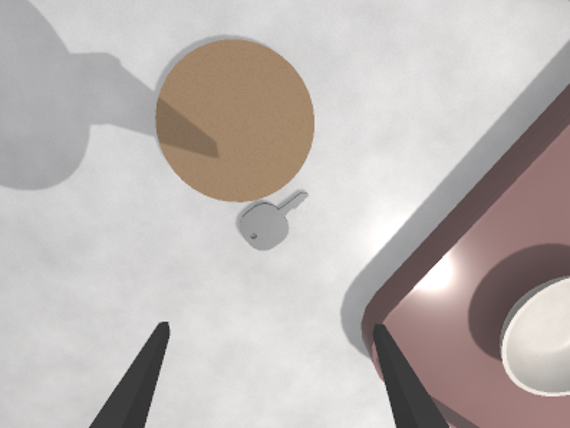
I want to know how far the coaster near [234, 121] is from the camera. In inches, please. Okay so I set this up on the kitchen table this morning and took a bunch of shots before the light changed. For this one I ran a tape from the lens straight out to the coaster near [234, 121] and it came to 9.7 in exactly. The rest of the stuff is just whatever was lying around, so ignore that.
9.7 in

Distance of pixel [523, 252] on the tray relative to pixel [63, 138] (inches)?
15.4 in

